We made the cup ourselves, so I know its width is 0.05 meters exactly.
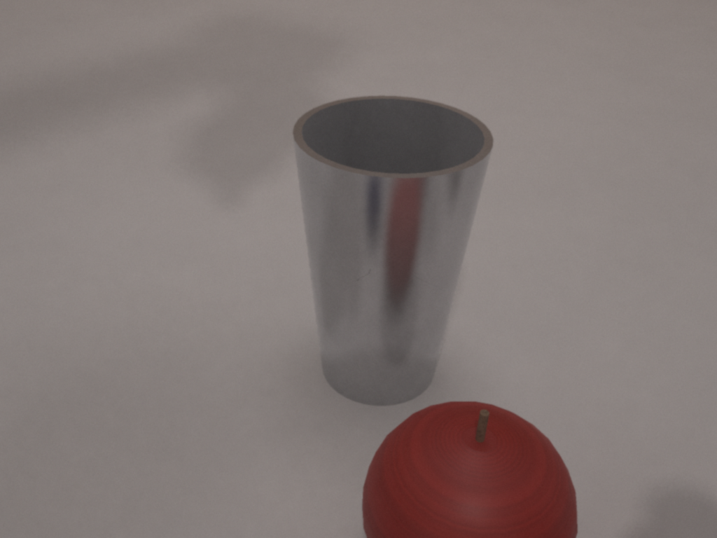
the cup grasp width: 0.05 meters
